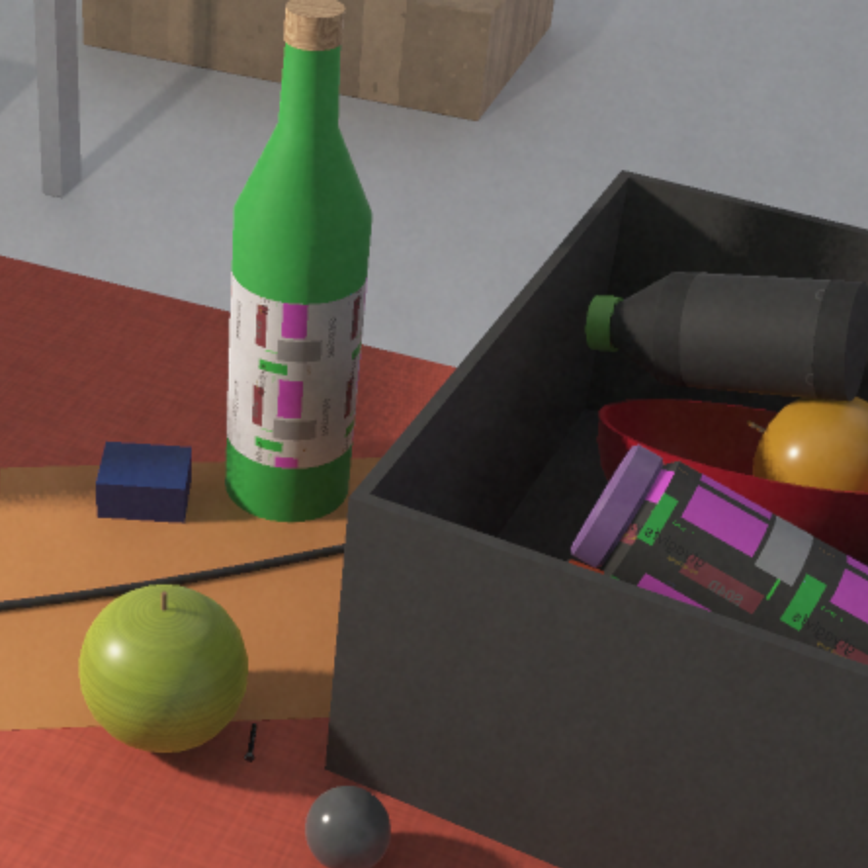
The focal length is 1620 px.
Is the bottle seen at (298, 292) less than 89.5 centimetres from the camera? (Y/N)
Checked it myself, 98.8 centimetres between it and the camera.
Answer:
N
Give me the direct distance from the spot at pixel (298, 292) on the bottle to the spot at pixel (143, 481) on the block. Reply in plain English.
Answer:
In the real scene, the spot at pixel (298, 292) on the bottle and the spot at pixel (143, 481) on the block are separated by 17.8 centimetres, point to point.
